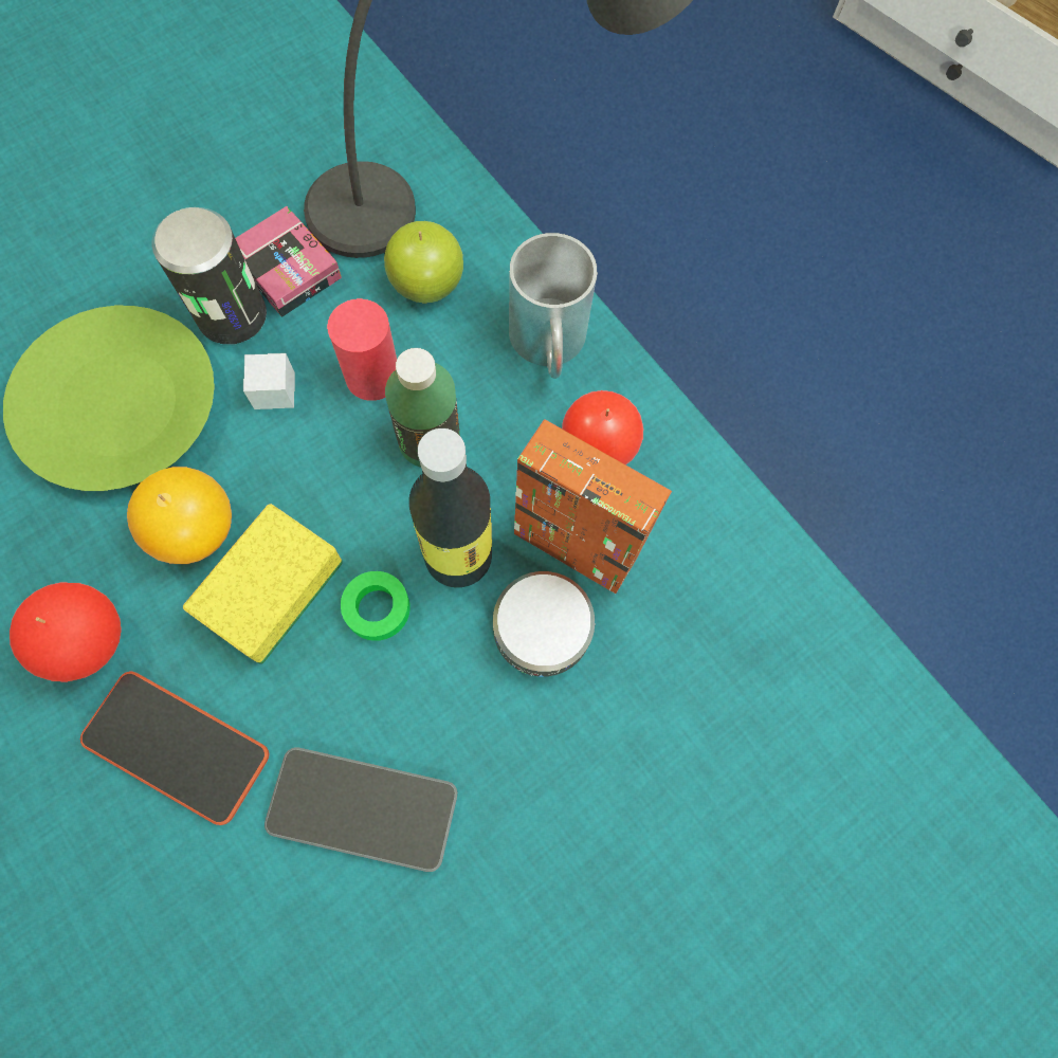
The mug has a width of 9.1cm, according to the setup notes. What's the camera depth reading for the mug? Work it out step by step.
True size = 9.1 cm (as stated)
Opposite edges: (509, 303), (591, 307)
Size in the image = sqrt((591 - 509)^2 + (307 - 303)^2) = 82 px
Focal length: about 870 px
Distance = focal length * true size / size in the image = 870 * 9.1 / 82 = 96.5 cm
